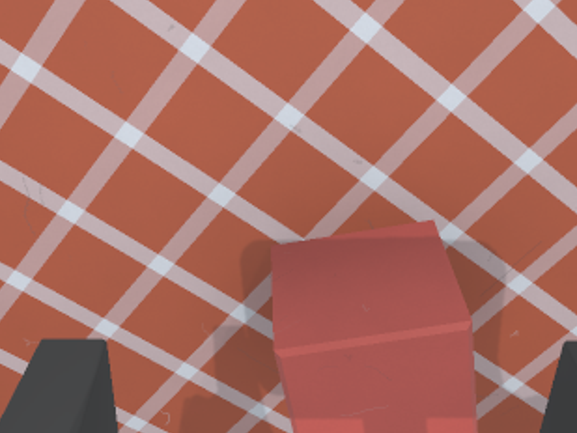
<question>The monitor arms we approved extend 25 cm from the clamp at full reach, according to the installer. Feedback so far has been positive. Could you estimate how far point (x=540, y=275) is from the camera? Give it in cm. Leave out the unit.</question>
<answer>22.3</answer>
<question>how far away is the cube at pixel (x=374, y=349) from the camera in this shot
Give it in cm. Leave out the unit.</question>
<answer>17.4</answer>
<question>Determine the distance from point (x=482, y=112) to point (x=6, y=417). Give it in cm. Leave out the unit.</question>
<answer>14.5</answer>
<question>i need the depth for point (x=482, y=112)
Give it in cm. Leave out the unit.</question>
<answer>19.4</answer>
